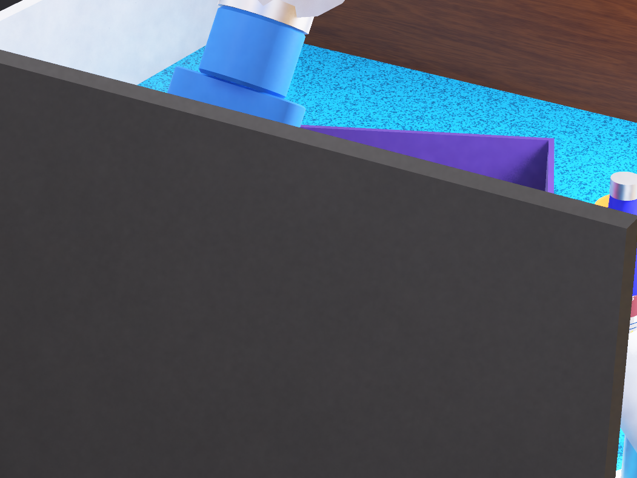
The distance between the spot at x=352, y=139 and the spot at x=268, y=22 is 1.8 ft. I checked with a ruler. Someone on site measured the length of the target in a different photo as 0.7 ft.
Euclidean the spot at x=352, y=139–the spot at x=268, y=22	1.8 ft
